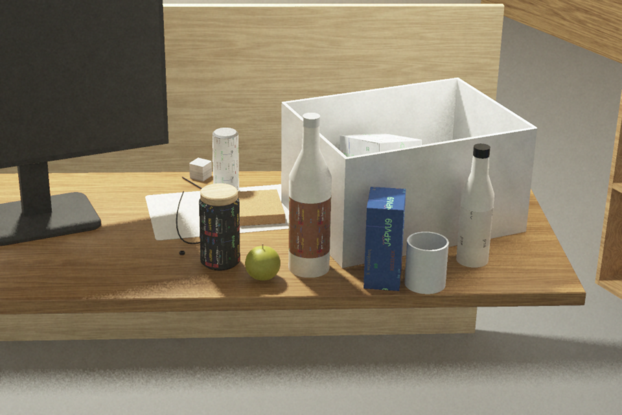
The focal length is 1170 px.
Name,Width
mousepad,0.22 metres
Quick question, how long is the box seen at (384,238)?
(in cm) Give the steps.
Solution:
Depth ≈ 209.5 cm
Edge pixels: (381, 289), (387, 187)
Apparent size = √((387 − 381)² + (289 − 187)²) = 102 px
True size = depth × apparent size ÷ focal length = 209.5 × 102 ÷ 1170 = 18.3 cm
